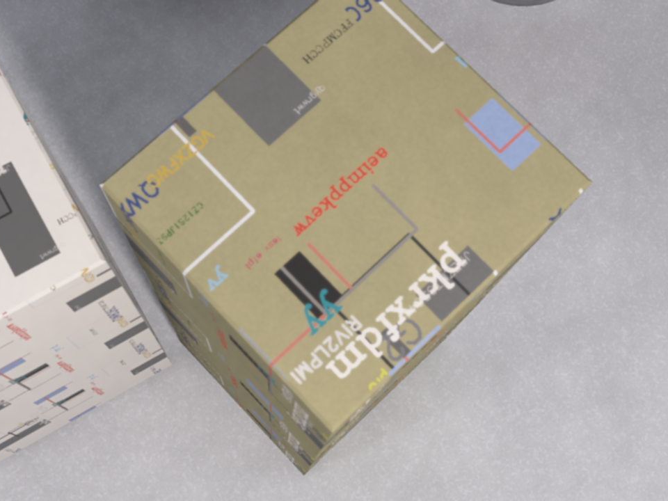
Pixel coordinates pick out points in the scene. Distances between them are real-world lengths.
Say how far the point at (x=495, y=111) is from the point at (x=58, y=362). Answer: 0.151 metres.
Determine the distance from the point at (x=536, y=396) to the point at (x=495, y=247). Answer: 0.202 metres.
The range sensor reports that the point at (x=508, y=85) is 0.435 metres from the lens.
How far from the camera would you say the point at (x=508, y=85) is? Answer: 0.435 metres.
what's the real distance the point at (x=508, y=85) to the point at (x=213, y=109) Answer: 0.241 metres.
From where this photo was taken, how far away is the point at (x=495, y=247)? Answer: 0.214 metres.
